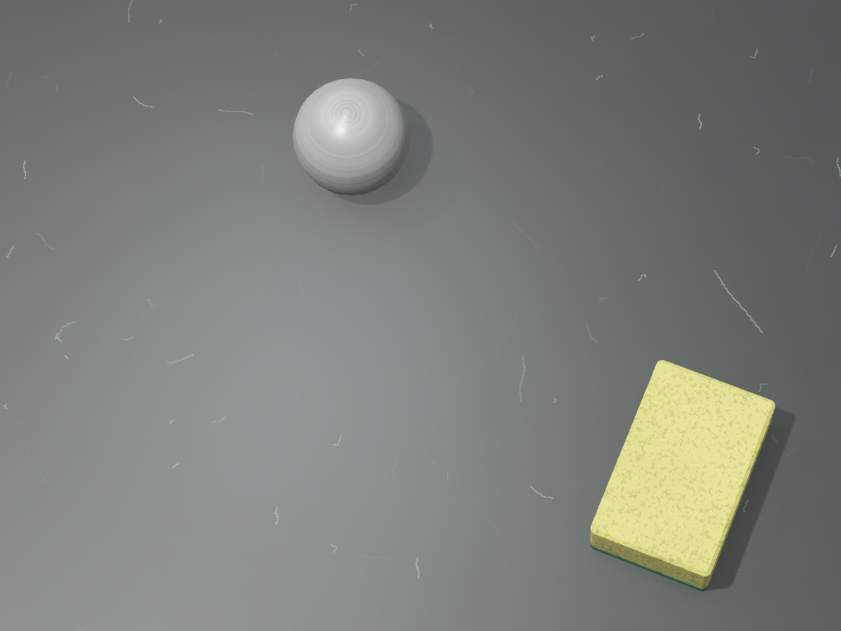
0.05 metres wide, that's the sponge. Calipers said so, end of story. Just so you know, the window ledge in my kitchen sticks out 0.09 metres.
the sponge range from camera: 0.93 metres
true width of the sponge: 0.05 metres
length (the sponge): 0.08 metres
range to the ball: 0.97 metres
